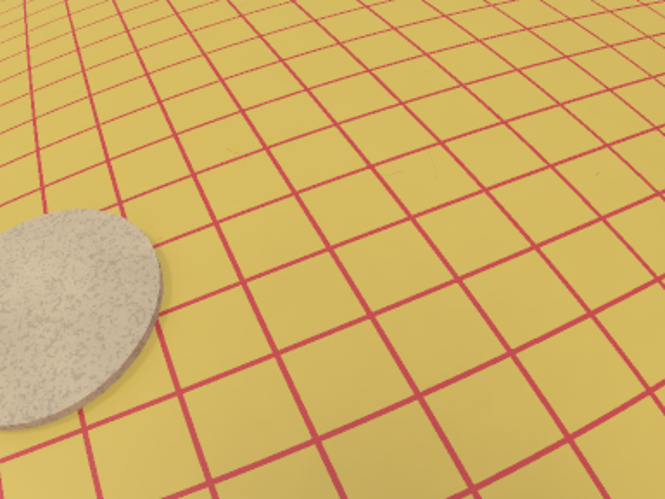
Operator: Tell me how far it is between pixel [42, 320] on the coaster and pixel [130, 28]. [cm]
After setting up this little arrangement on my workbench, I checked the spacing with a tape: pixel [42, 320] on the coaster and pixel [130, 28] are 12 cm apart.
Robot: 12
